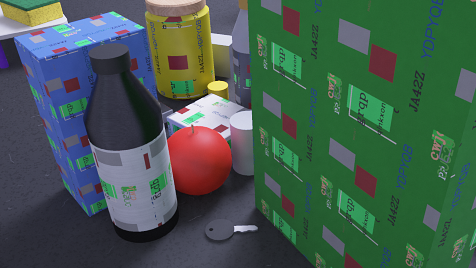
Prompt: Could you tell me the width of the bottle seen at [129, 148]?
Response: 61 mm

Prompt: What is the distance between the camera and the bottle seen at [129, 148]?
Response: 369 mm

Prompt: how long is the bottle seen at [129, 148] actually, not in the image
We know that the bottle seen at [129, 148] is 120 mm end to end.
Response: 120 mm

